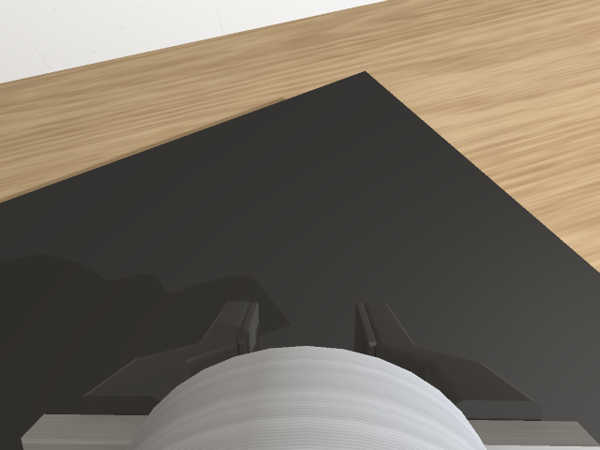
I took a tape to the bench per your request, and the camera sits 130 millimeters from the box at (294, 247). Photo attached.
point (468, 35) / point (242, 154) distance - 238 millimeters.
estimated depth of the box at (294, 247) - 130 millimeters.
